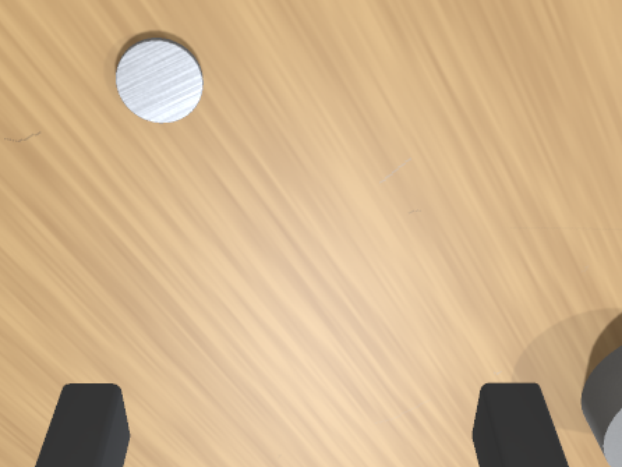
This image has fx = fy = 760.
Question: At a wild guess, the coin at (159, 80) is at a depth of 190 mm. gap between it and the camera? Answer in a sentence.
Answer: The coin at (159, 80) sits 179 mm from the camera.

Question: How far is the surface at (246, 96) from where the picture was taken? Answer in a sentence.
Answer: The surface at (246, 96) sits 185 mm from the camera.

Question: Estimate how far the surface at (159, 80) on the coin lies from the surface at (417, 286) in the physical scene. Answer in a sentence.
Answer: Measured in 3D, the distance from the surface at (159, 80) on the coin to the surface at (417, 286) is 93 mm.

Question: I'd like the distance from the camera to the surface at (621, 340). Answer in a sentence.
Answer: The distance between the lens and the surface at (621, 340) is 236 mm.

